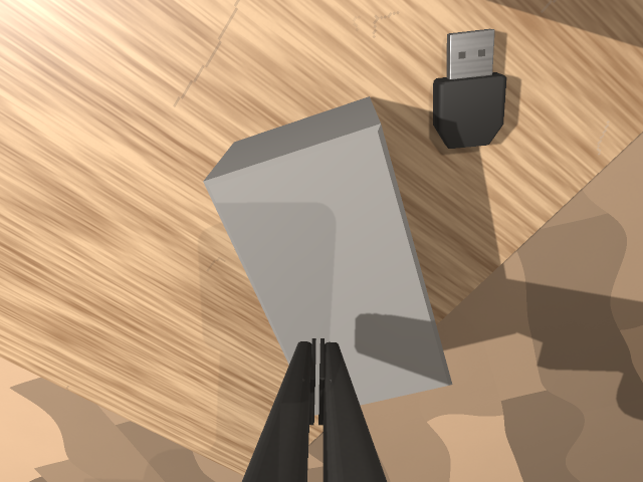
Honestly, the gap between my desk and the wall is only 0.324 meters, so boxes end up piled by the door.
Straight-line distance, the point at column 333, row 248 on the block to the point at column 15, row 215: 0.119 meters.
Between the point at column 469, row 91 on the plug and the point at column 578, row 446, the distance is 0.172 meters.
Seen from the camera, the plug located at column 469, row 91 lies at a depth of 0.128 meters.
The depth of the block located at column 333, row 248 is 0.117 meters.
